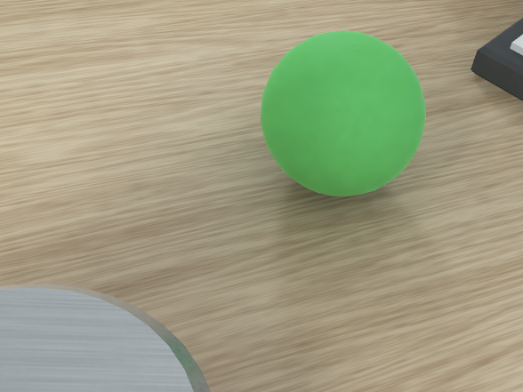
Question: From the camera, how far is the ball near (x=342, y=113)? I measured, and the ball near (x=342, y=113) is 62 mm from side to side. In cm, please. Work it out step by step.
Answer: Physical size = 6.2 cm, as given
Edges: (261, 113), (424, 113)
Size in the image = 424 - 261 = 163 px
Focal length ≈ 710 px
Distance from the camera = focal length * physical size / size in the image = 710 * 6.2 / 163 = 27.0 cm
